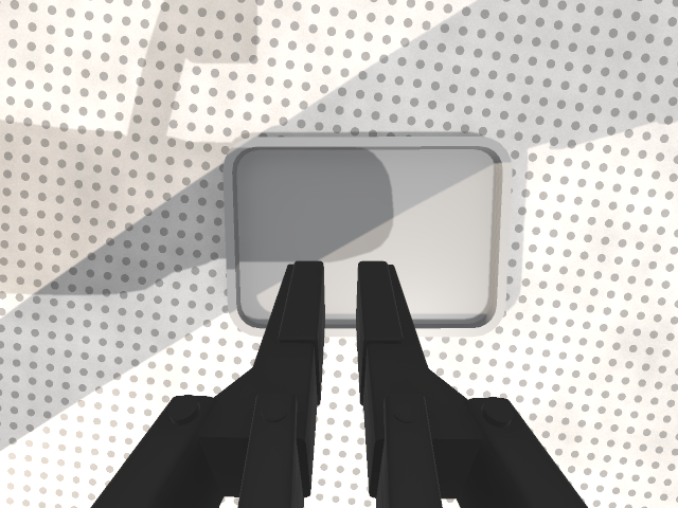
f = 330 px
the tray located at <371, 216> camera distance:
18.4 centimeters.
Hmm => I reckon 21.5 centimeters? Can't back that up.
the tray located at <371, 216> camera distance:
18.4 centimeters.
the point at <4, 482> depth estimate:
20.4 centimeters.
